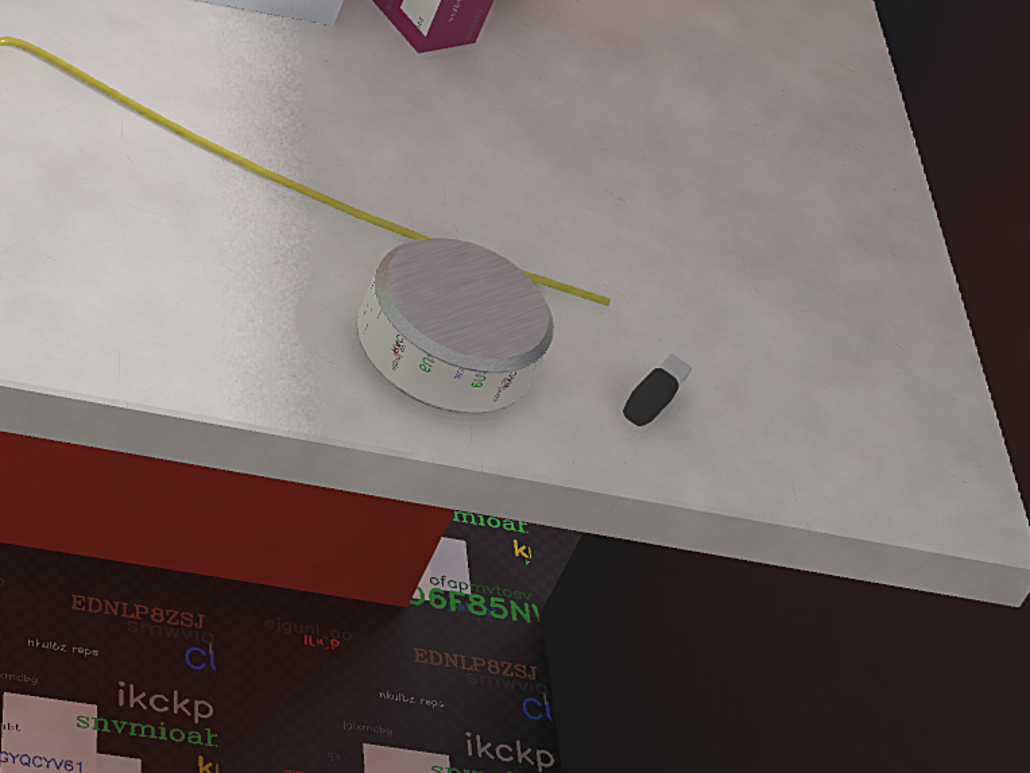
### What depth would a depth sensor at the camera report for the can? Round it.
approximately 4 feet

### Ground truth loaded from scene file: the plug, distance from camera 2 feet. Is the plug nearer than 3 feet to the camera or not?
yes

